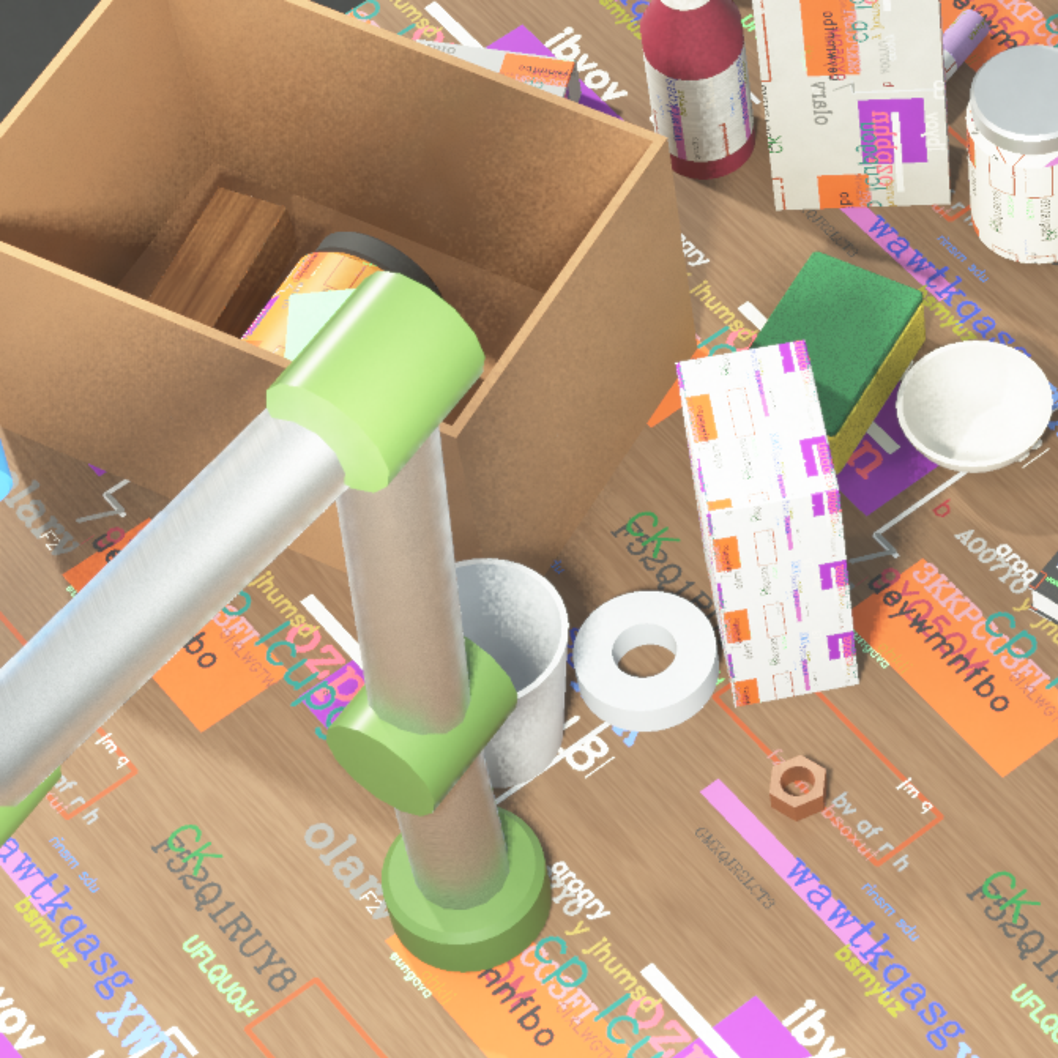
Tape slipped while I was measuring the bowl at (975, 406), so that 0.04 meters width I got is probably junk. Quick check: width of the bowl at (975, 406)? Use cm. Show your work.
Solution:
Depth: about 215.8 cm
Opposite edges: (897, 406), (1050, 406)
Span in pixels = 1050 - 897 = 153 px
Focal length: about 4250 px
True span = depth * span in pixels / focal length = 215.8 * 153 / 4250 = 7.8 cm
